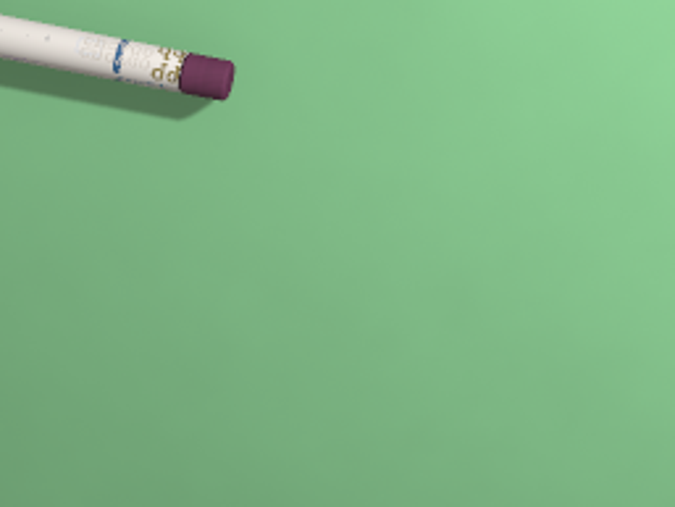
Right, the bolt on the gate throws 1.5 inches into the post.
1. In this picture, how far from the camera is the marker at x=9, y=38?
11.6 inches.
